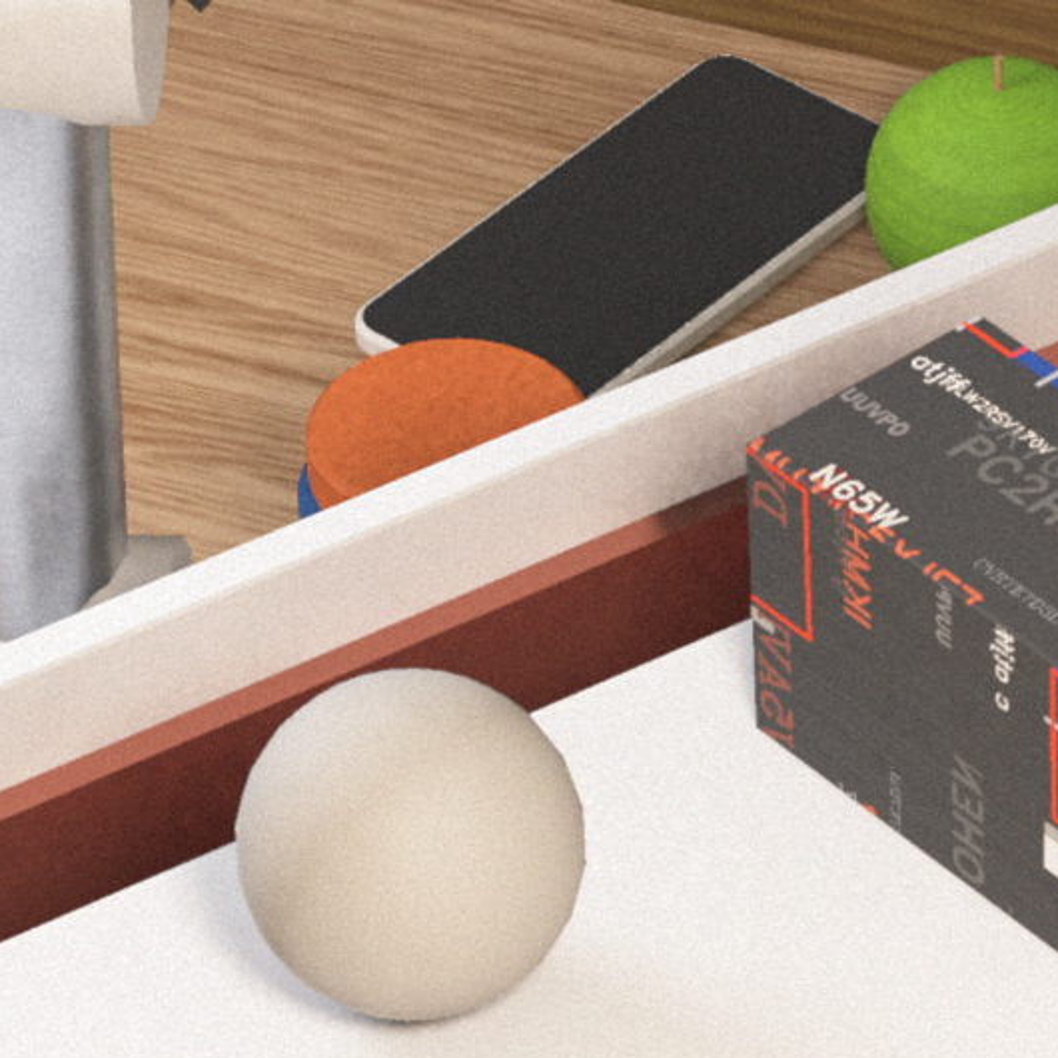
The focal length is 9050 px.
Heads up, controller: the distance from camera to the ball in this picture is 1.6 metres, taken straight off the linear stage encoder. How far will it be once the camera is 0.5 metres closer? 1.1 metres
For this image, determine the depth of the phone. approx. 2.3 metres
